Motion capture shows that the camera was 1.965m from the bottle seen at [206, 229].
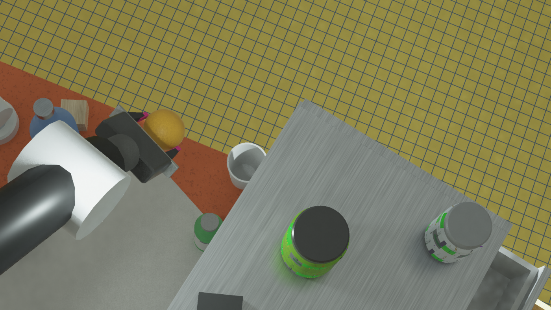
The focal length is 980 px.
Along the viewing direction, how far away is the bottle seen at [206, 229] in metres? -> 1.965 metres
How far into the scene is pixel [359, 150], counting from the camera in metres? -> ~1.578 metres
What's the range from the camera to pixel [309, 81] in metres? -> ~3.428 metres
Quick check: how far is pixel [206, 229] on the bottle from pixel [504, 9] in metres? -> ~1.987 metres
